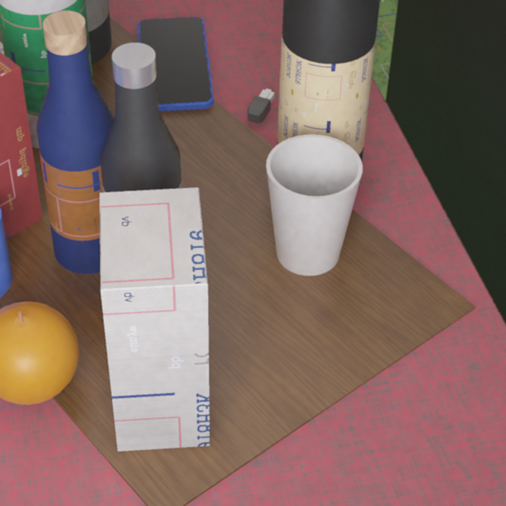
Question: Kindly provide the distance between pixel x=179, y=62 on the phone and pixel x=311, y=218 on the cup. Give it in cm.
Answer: ~31.4 centimetres

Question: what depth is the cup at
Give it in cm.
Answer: ~95.3 centimetres

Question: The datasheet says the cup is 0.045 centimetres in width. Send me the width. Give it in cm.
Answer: 0.045 centimetres can't be right. It looks like about 6.6 centimetres.

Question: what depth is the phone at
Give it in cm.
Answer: ~120.1 centimetres

